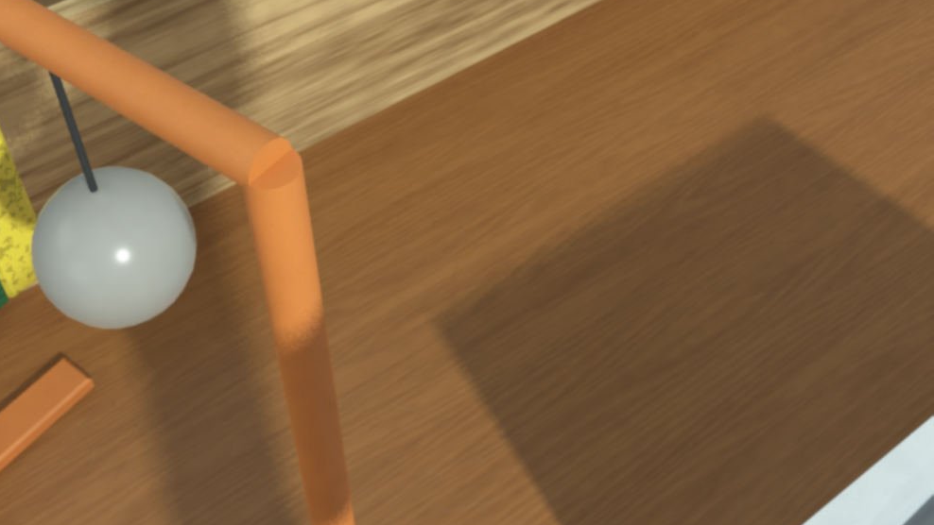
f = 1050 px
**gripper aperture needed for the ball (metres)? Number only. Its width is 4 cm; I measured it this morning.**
0.04

